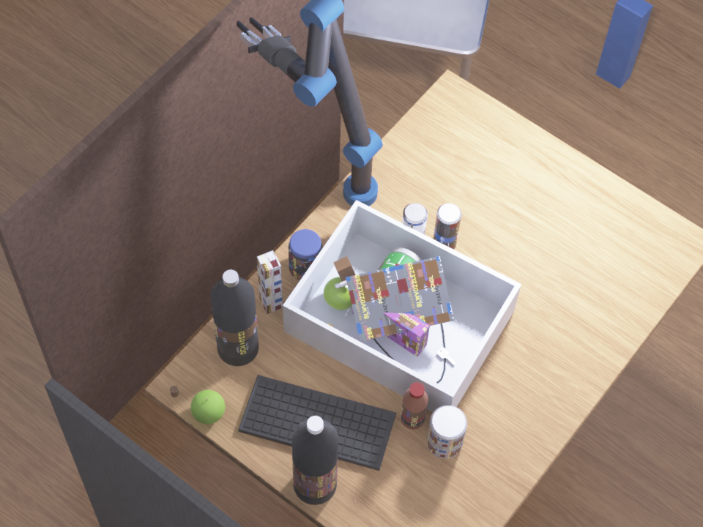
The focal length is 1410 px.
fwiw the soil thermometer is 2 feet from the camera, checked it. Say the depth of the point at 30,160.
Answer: About 13.7 feet.
